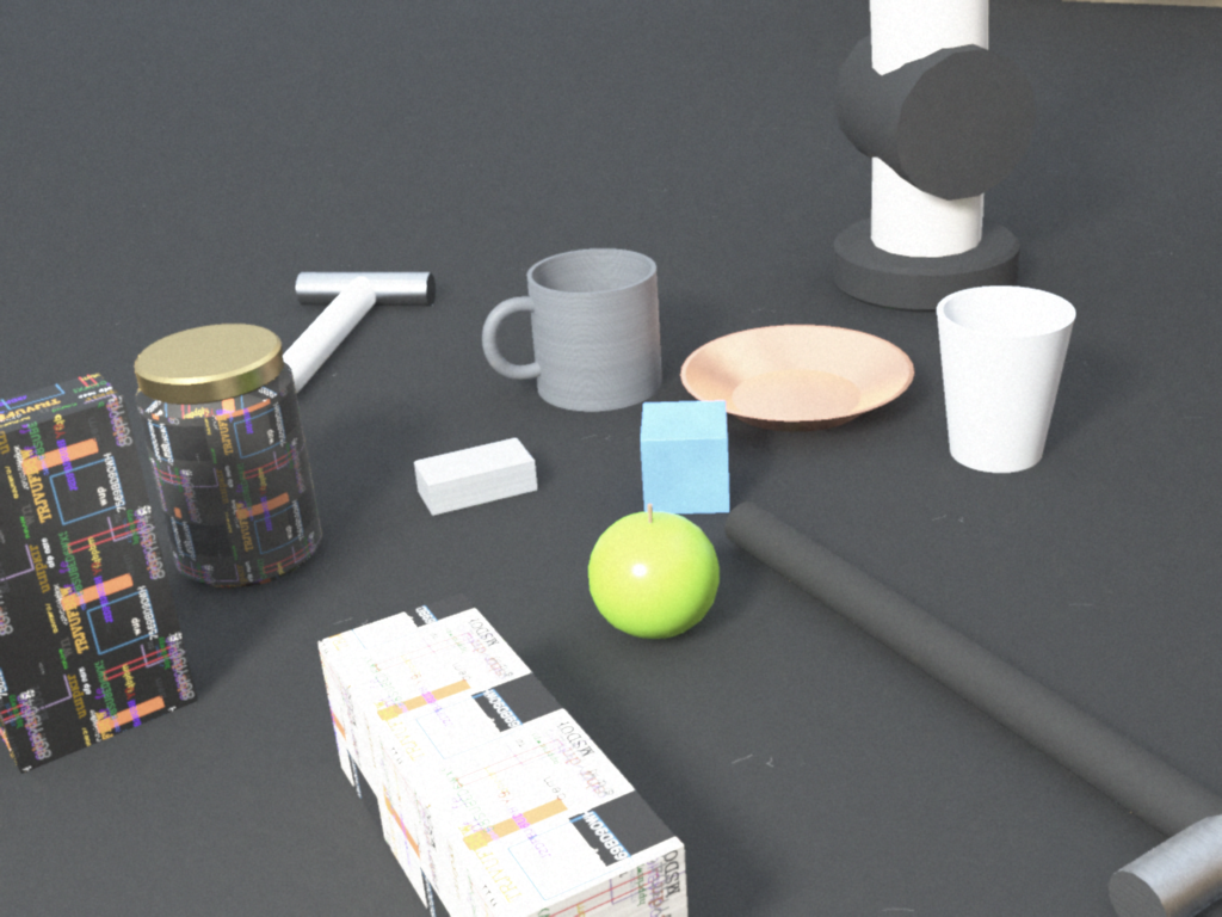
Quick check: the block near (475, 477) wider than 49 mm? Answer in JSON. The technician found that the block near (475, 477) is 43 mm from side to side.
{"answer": false}
